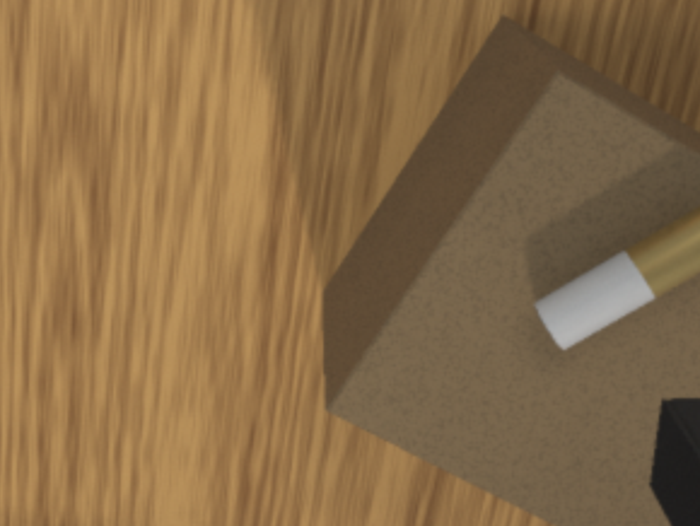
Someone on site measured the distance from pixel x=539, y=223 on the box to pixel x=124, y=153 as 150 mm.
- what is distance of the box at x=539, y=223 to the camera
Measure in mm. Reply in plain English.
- The camera is separated from the box at x=539, y=223 by 273 mm.
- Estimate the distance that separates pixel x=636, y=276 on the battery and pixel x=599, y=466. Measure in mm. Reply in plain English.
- Measured point to point, pixel x=636, y=276 on the battery and pixel x=599, y=466 are 71 mm apart.
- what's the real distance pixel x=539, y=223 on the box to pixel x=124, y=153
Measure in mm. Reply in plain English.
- Pixel x=539, y=223 on the box and pixel x=124, y=153 are 150 mm apart.
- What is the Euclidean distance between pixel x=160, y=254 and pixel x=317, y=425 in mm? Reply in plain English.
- Measured in 3D, the distance from pixel x=160, y=254 to pixel x=317, y=425 is 93 mm.
